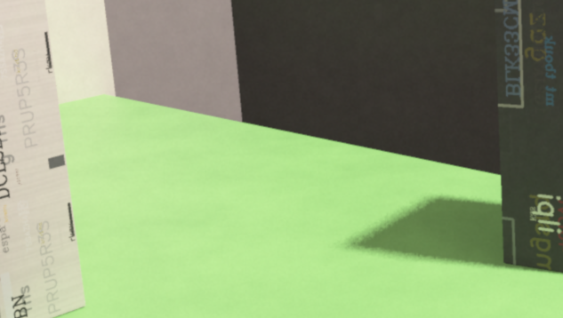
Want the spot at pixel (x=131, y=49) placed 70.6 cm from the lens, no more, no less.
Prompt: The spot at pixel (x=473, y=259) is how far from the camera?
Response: 57.6 cm

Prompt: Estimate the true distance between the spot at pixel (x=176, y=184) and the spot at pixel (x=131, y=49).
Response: 305.6 cm

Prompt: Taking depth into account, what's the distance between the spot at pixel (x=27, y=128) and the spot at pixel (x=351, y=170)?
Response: 28.4 cm

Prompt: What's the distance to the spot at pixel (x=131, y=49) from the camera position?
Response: 375.9 cm

